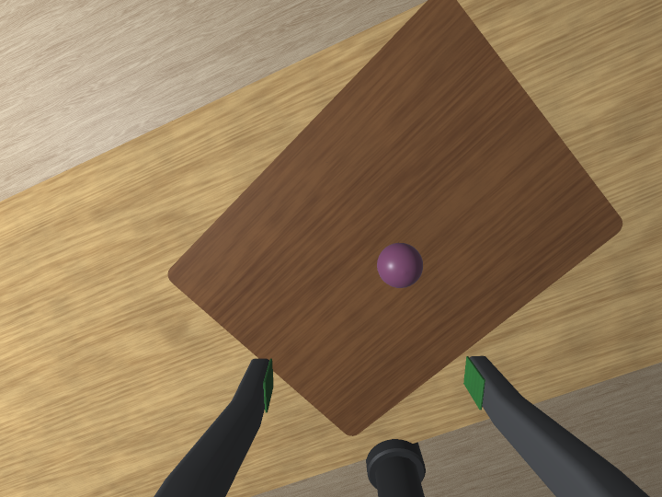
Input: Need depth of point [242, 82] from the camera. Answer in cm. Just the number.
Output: 100.9
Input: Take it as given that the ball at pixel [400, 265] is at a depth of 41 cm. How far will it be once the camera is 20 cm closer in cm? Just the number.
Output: 21
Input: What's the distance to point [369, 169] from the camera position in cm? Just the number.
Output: 43.6
